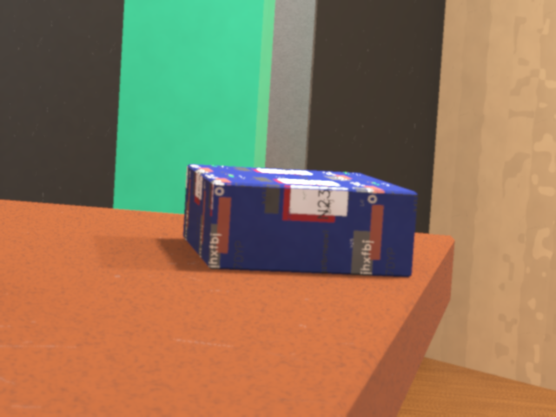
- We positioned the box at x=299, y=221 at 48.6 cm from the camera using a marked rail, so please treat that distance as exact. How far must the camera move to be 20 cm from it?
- 28.6 cm.
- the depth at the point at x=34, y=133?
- 353 cm.
